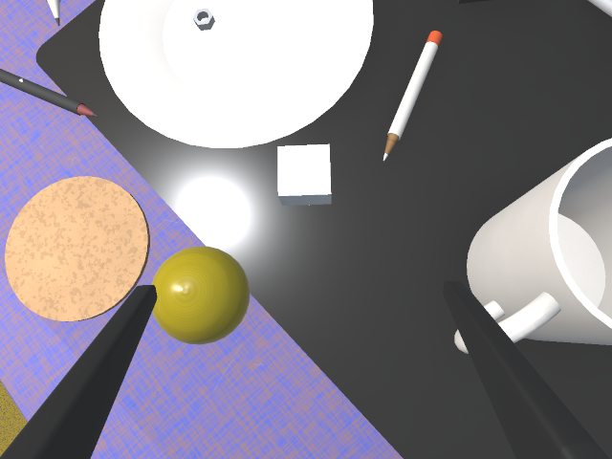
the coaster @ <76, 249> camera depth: 29.8 cm.
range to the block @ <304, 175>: 27.9 cm.
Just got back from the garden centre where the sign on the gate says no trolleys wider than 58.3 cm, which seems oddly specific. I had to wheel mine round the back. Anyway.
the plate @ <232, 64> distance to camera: 32 cm.
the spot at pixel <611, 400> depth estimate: 26.1 cm.
